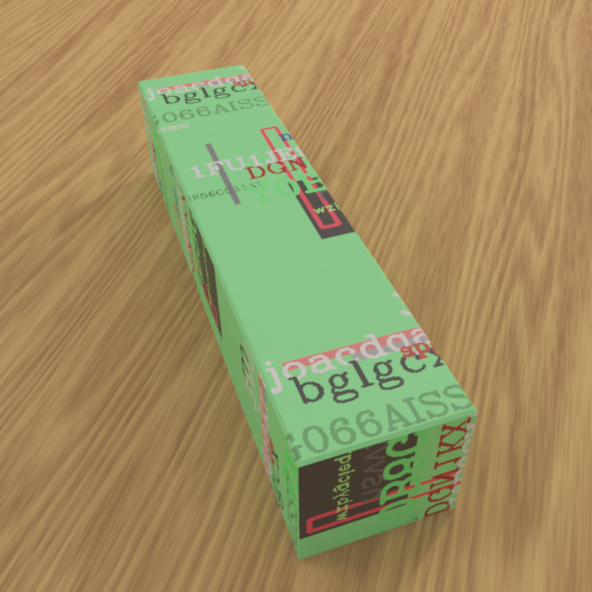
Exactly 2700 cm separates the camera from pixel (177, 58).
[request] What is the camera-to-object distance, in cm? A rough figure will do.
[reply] About 38 cm, going by the photo. Is 2700 cm a typo?
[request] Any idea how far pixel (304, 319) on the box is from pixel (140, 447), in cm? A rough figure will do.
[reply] 6 cm
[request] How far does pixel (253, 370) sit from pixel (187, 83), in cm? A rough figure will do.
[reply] 14 cm
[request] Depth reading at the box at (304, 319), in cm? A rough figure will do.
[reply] 18 cm
